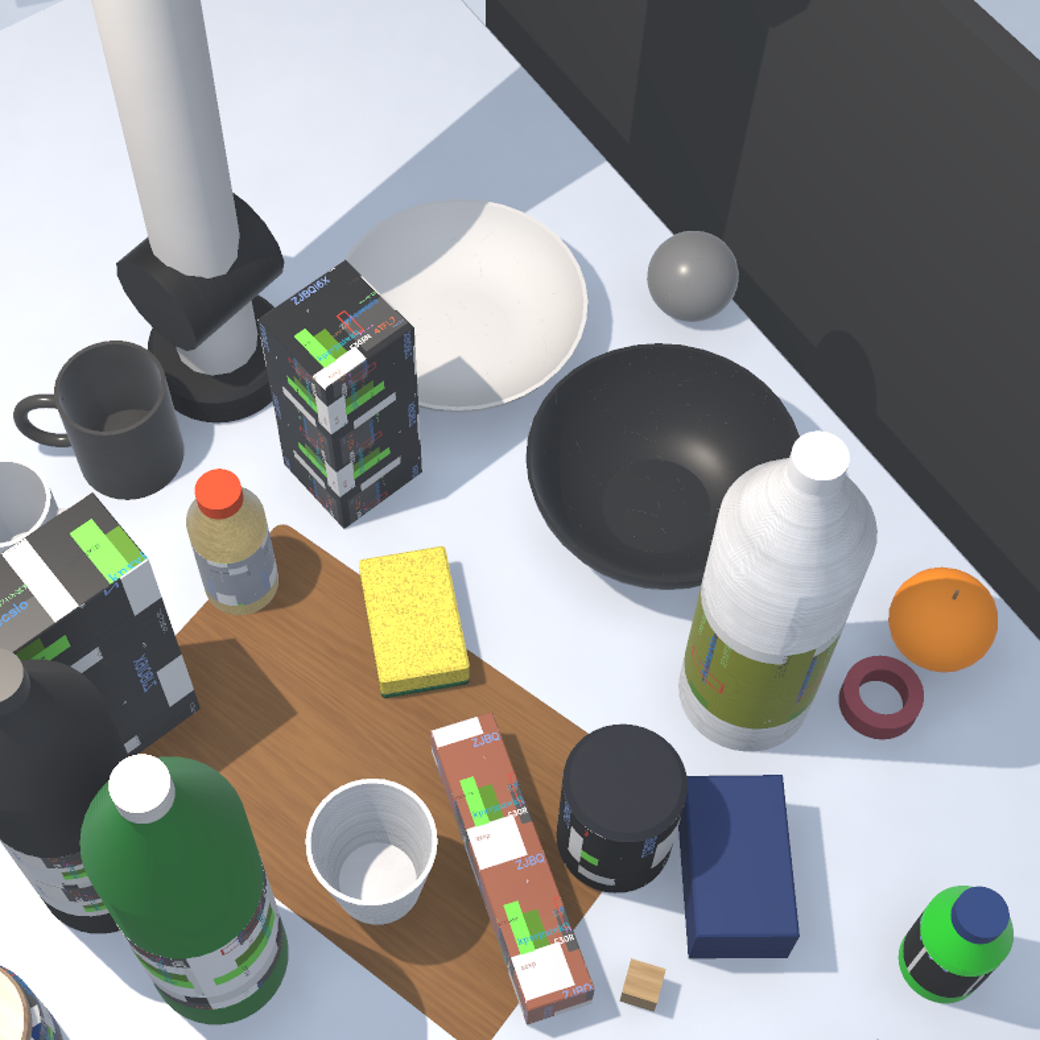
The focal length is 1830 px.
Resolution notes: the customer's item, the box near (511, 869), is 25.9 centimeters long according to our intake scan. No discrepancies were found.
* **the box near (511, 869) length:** 25.9 centimeters
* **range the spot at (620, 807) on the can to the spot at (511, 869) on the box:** 13.1 centimeters
